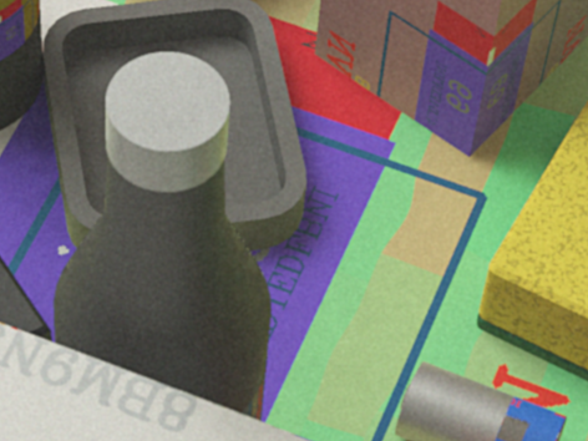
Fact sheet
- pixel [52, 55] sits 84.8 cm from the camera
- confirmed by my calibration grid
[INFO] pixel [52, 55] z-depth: 84.8 cm
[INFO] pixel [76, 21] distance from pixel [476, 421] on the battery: 21.3 cm
